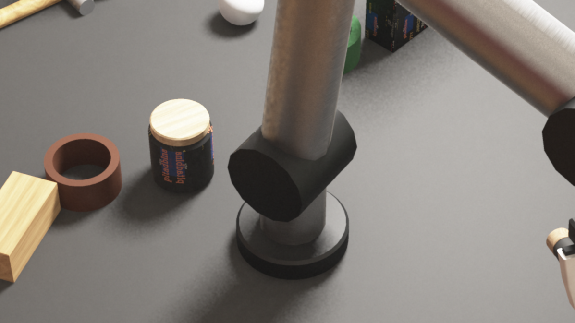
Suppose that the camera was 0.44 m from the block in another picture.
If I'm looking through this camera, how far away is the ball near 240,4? 2.27 m.
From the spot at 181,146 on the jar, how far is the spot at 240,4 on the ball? 0.34 m.
